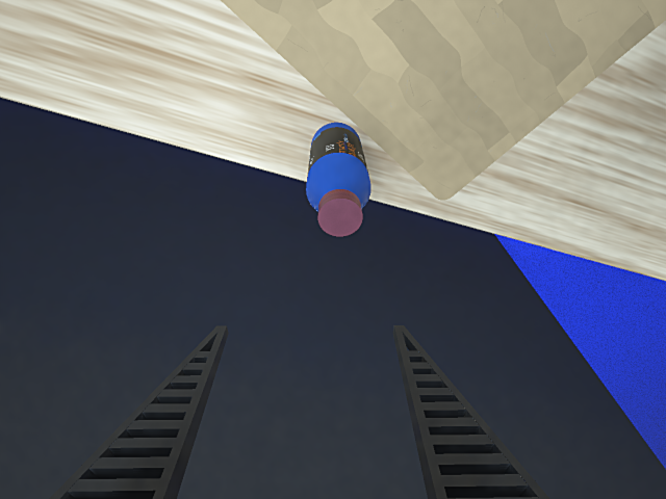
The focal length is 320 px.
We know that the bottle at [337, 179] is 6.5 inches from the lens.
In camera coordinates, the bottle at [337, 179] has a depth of 6.5 inches.
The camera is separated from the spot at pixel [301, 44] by 7.7 inches.
